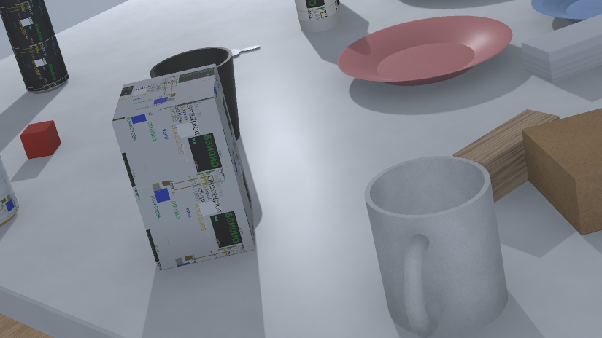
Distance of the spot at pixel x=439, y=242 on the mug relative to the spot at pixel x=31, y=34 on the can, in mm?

Roughly 696 millimeters in a straight line.

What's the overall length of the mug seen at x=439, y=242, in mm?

That's around 103 millimeters.

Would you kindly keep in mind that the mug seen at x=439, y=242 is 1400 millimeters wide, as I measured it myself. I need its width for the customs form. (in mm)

About 67 millimeters, going by the photo. Is 1400 millimeters a typo?

